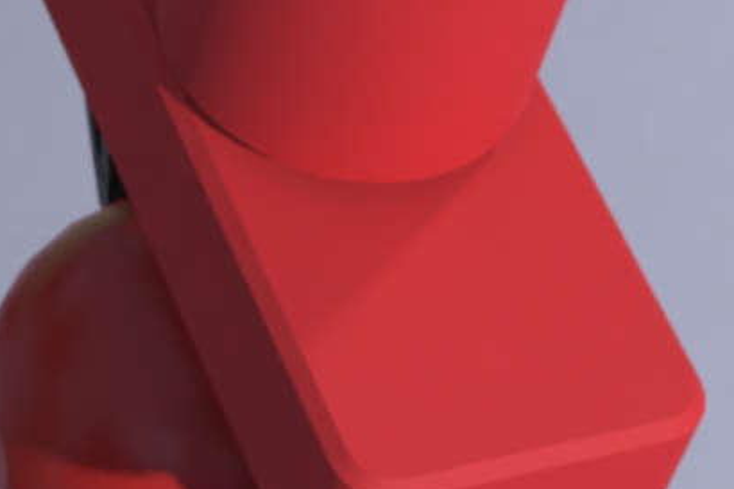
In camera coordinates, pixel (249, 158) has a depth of 0.441m.
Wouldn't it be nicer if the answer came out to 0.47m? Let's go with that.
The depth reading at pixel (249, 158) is 0.441m.
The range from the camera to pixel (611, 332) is 0.436m.
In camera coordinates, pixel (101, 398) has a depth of 0.487m.
